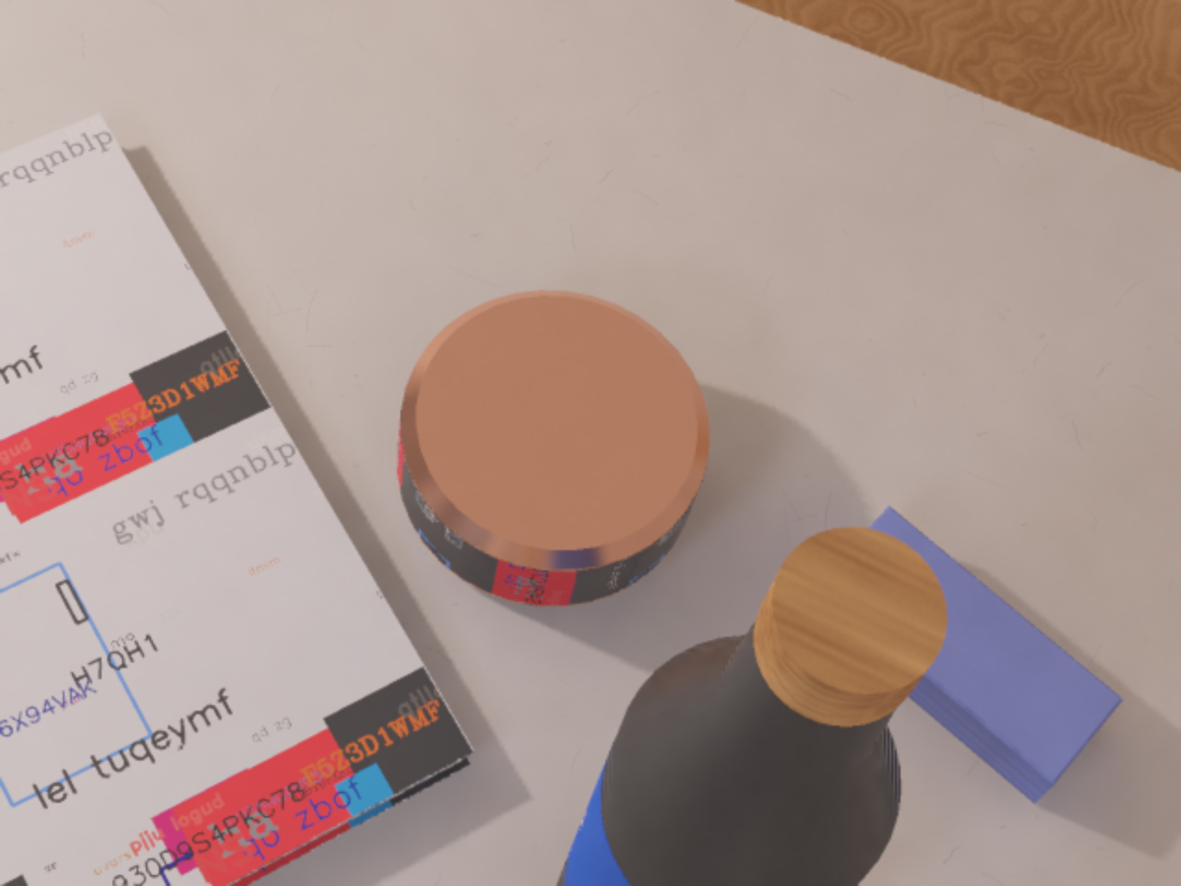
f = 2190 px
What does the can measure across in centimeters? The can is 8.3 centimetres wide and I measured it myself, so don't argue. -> 8.3 centimetres
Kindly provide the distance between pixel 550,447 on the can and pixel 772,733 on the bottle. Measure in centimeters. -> 21.2 centimetres
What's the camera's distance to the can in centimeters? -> 59.1 centimetres
